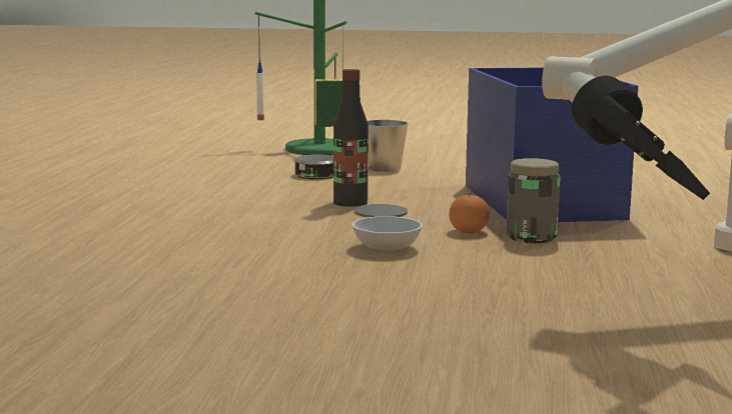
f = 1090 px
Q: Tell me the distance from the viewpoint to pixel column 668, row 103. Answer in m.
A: I'd say 3.23 meters.
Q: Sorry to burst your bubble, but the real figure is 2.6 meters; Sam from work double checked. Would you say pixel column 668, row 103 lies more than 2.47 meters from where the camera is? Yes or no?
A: Yes
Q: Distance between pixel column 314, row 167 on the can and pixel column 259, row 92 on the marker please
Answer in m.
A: 0.28 meters
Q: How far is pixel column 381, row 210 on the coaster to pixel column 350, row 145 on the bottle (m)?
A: It comes to 0.1 meters.
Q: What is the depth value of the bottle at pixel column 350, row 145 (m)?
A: The camera is 1.49 meters from the bottle at pixel column 350, row 145.
